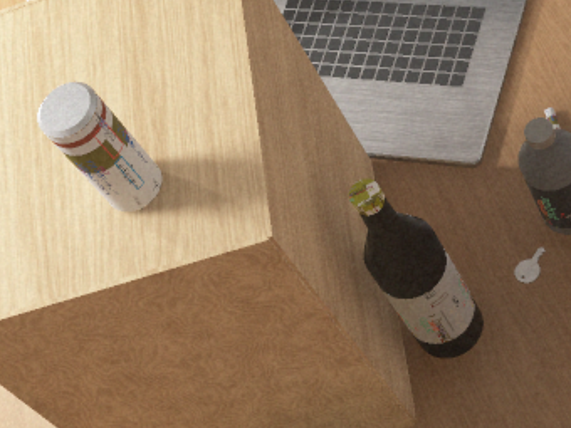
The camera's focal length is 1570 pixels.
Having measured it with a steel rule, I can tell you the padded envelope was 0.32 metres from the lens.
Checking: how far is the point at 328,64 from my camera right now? 1.91 metres
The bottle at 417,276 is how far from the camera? 1.52 metres
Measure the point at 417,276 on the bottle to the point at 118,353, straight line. 0.3 metres
